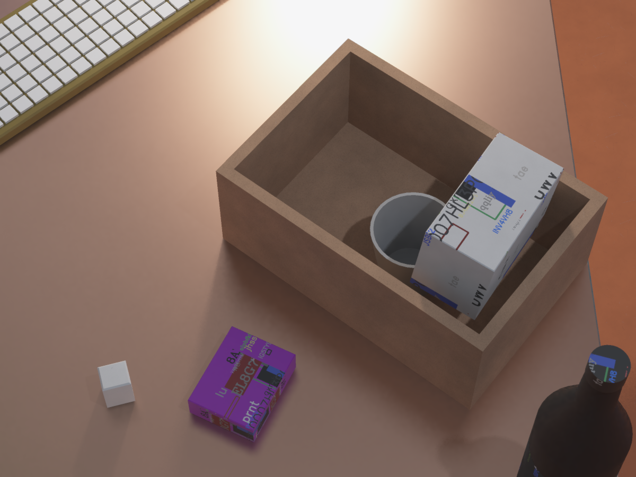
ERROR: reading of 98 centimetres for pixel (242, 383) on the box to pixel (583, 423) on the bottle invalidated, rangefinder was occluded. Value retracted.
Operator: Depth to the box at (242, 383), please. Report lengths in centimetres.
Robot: 131 centimetres
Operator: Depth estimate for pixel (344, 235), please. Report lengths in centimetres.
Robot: 142.2 centimetres
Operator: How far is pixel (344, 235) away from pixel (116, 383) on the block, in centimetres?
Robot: 27.8 centimetres
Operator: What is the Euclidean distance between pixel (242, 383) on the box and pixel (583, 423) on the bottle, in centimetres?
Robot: 36 centimetres
